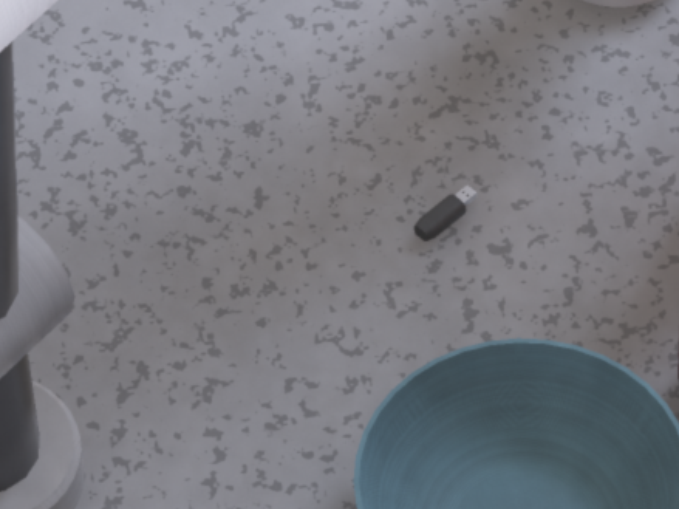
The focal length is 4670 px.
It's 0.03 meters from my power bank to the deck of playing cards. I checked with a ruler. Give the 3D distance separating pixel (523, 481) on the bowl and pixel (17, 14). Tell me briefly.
~0.53 meters
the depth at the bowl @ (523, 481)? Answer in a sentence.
The depth is 2.68 meters.
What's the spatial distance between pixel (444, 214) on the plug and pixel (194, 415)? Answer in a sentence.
The distance is about 0.2 meters.
